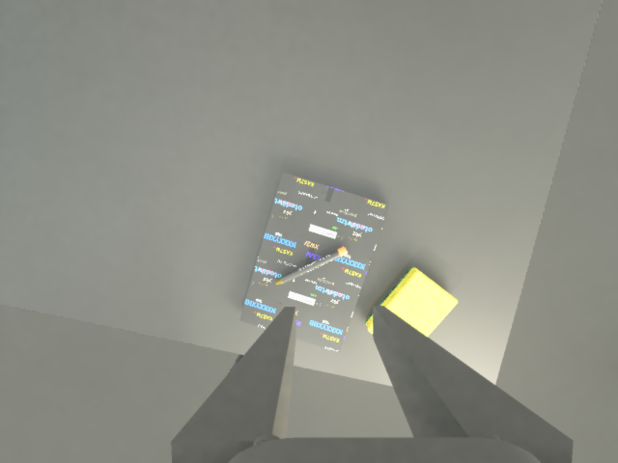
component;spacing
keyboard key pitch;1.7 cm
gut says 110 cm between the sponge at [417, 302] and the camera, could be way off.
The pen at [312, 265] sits 39 cm from the camera.
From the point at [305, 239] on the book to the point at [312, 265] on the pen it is 3.6 cm.
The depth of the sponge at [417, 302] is 38.7 cm.
